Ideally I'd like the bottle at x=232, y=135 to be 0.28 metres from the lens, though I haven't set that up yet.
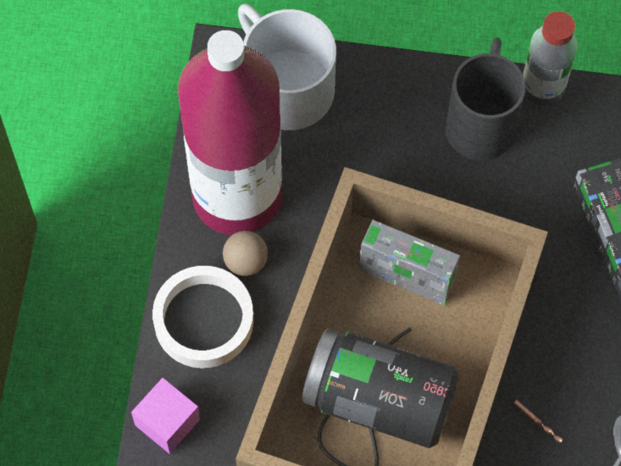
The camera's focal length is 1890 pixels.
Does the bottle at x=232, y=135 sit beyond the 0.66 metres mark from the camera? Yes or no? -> Yes
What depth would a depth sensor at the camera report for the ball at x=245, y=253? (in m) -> 1.78
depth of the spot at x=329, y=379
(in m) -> 1.7
